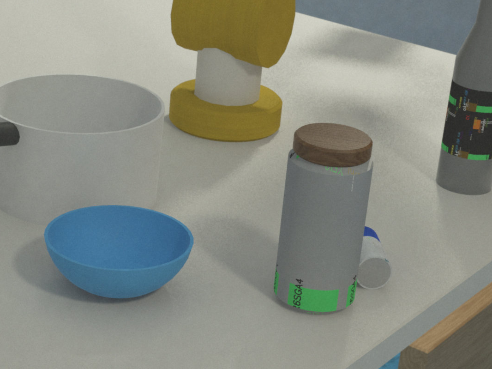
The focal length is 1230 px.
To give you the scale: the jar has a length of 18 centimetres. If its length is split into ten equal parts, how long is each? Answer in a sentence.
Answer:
That comes to 1.8 centimetres.
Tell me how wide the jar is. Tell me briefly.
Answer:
7.7 centimetres wide.
